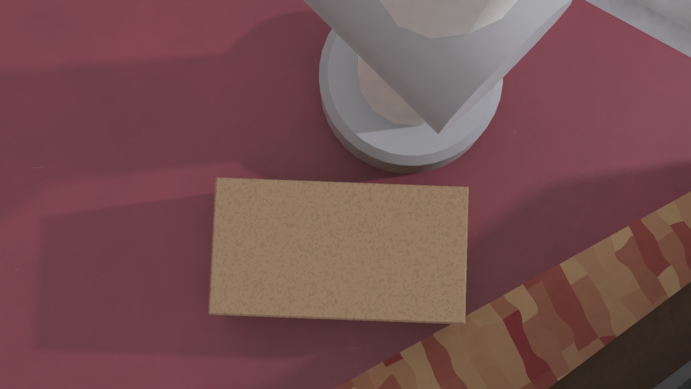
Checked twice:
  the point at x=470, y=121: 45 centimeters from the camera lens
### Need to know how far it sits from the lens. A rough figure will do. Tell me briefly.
The camera is 45 centimeters from the point at x=470, y=121.

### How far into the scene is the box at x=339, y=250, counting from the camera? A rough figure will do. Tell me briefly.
That's 43 centimeters.

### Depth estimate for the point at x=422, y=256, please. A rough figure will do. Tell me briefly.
Depth: 43 centimeters.

